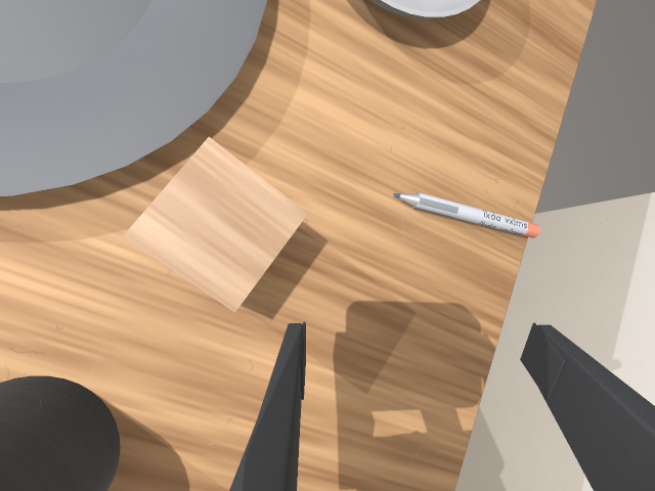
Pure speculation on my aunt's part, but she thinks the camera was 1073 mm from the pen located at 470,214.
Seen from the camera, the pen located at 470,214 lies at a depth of 221 mm.
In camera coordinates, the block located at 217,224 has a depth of 141 mm.
